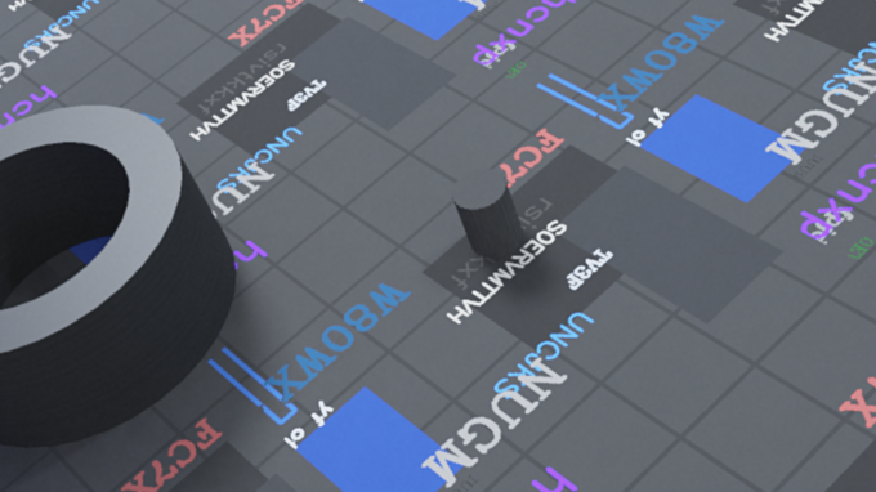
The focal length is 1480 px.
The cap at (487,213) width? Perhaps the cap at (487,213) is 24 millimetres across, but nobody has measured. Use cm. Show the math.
Depth ~ 47.2 cm
Edges: (463, 223), (513, 203)
Span in the image = sqrt((513 - 463)**2 + (223 - 203)**2) = 54 px
Physical span = depth * span in the image / focal length = 47.2 * 54 / 1480 = 1.7 cm
